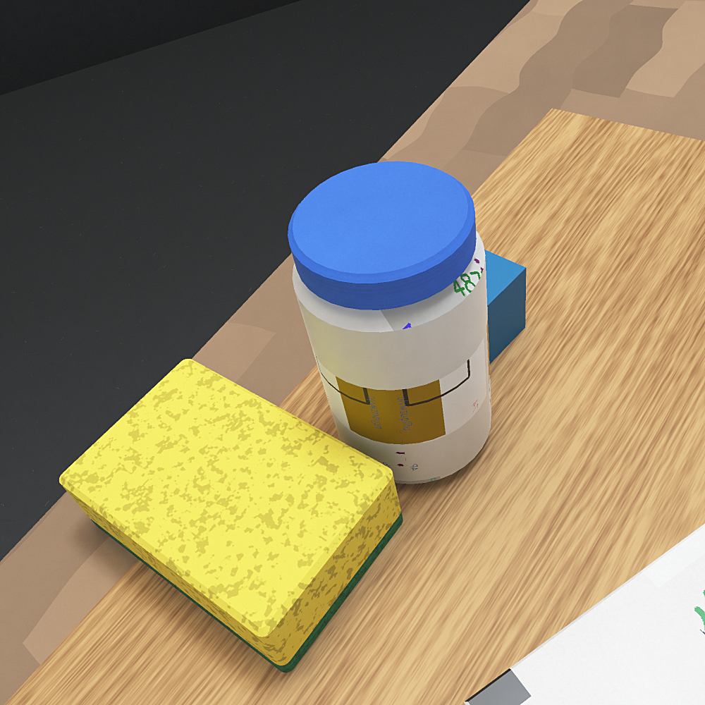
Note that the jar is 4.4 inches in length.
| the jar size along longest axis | 4.4 inches |
